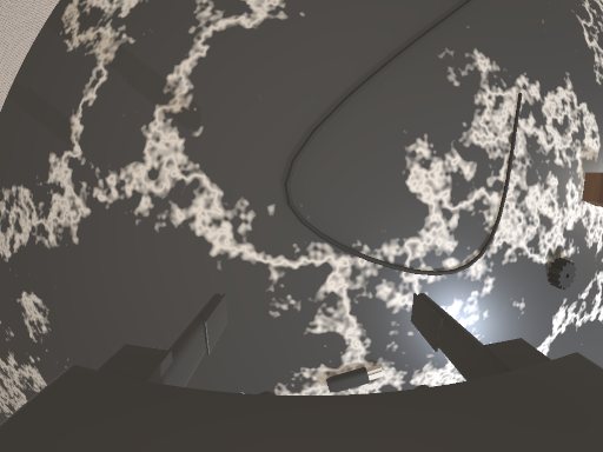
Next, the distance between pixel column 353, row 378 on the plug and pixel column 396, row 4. Looks like 0.368 metres.
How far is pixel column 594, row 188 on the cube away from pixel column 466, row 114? Roughly 0.196 metres in a straight line.
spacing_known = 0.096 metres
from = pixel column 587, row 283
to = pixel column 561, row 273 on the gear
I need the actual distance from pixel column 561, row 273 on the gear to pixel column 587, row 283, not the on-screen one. Based on your figure, 0.096 metres.
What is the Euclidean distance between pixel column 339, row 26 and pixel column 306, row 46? Straight line: 0.038 metres.
